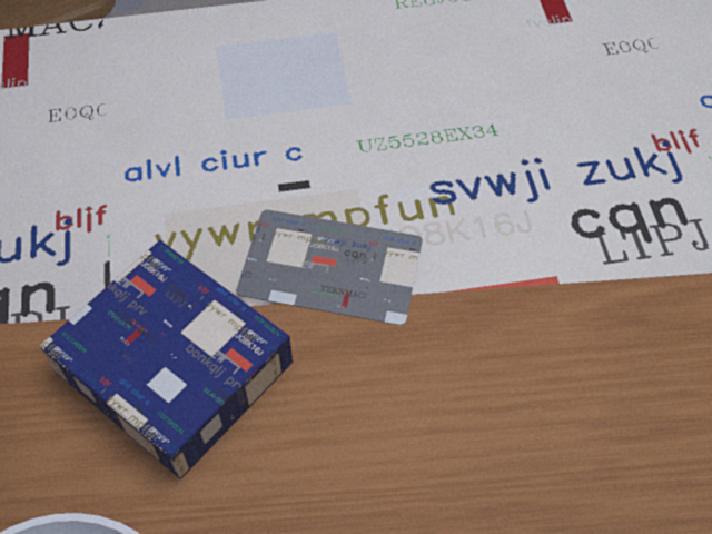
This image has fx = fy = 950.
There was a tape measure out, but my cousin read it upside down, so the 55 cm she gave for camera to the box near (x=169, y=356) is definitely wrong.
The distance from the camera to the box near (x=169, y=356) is 42 cm.
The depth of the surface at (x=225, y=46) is 56.7 cm.
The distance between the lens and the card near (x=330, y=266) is 47.8 cm.
